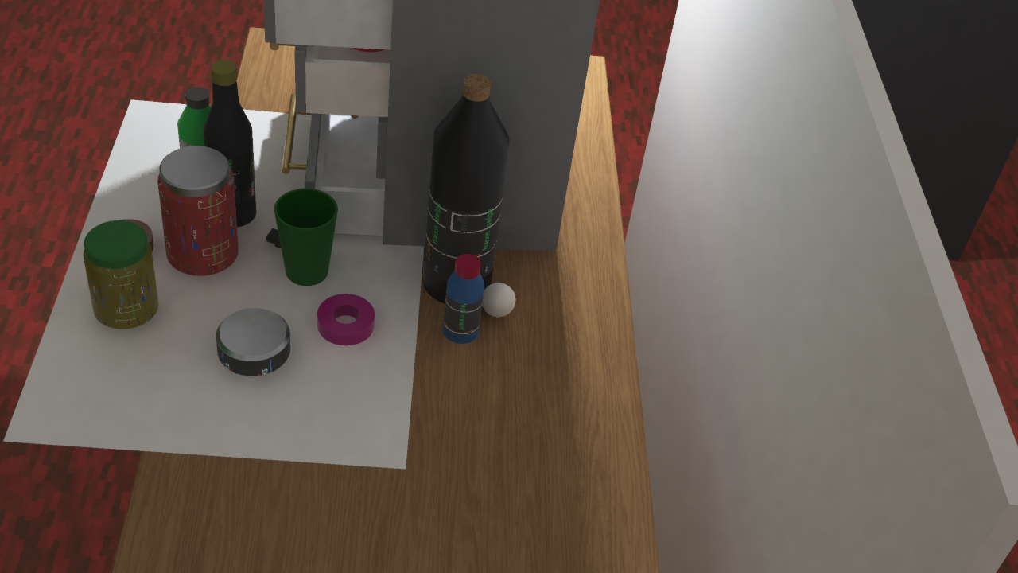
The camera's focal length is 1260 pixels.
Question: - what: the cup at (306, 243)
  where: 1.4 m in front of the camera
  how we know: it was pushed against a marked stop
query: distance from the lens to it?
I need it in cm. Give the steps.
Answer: Depth = 140.0 cm (as stated)
No estimate is needed, so the answer is 140.0 cm.
